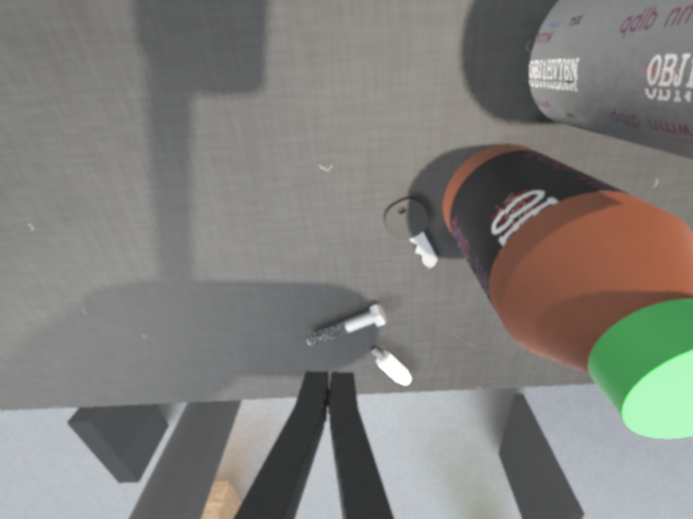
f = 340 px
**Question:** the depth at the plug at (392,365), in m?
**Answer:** 0.216

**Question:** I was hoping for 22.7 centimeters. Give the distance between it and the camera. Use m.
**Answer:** 0.216

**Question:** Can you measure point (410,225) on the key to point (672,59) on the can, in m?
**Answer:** 0.111

